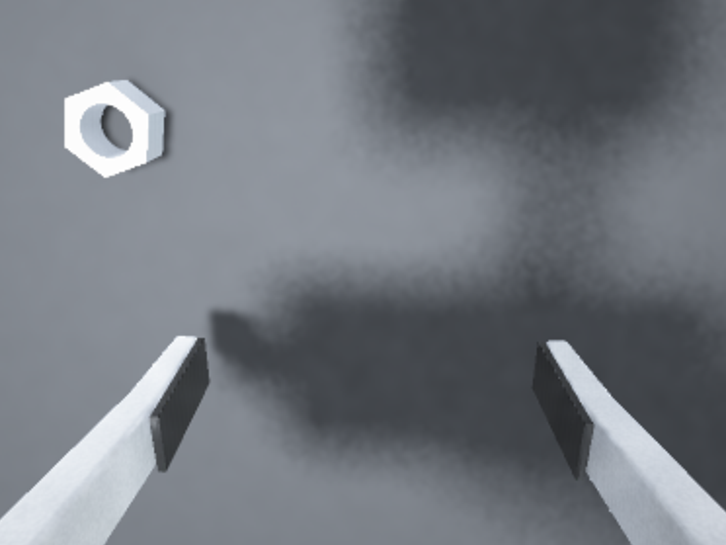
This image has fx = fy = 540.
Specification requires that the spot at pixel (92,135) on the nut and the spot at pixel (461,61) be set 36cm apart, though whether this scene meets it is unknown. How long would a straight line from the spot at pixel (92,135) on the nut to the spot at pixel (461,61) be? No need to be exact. Roughly 9cm.
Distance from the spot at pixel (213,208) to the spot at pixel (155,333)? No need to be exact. Roughly 4cm.
